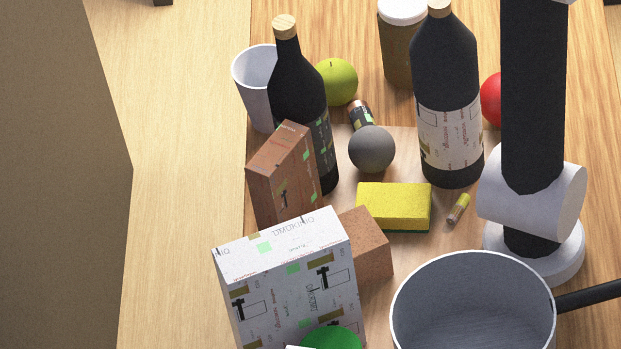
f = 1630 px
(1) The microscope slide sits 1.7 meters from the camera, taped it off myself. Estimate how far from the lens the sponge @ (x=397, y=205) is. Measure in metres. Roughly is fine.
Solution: 2.2 meters.
